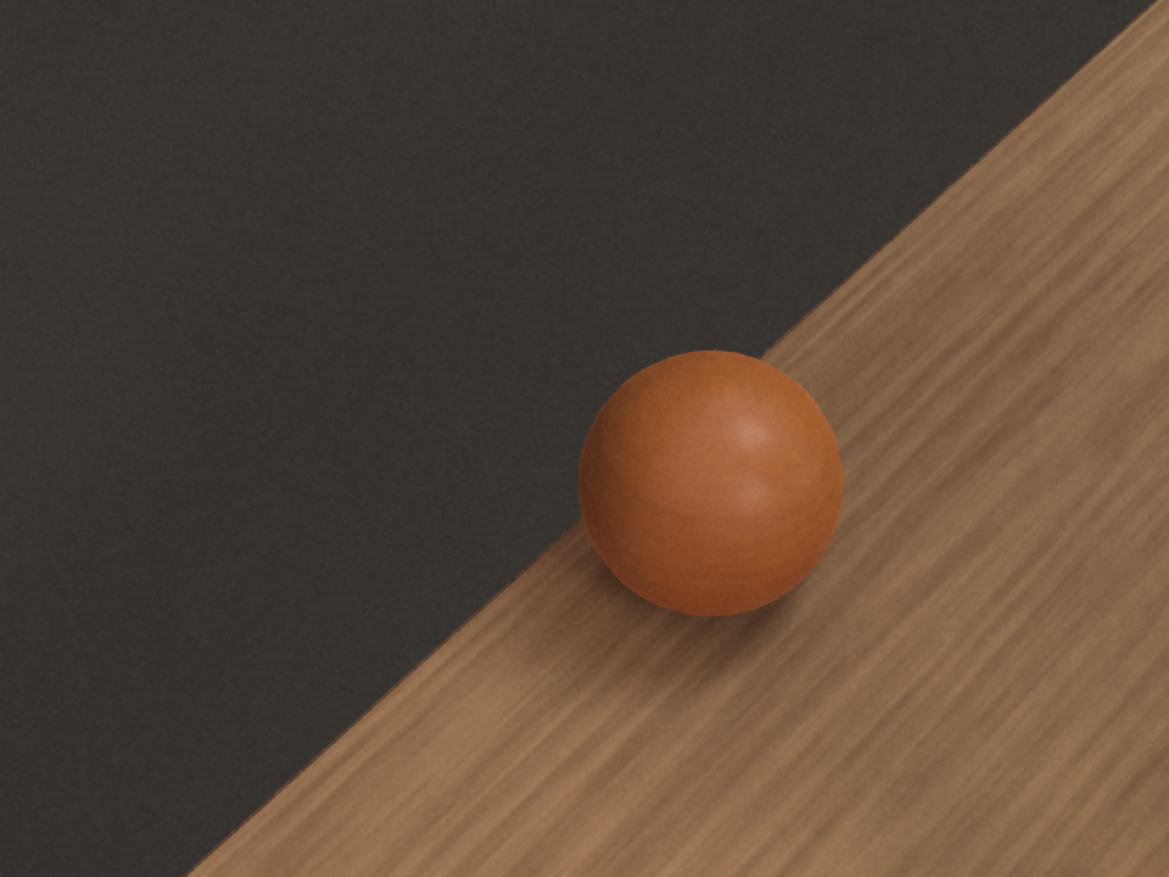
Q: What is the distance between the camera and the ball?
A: ~678 millimetres
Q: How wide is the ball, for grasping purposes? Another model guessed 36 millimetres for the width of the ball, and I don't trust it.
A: ~65 millimetres
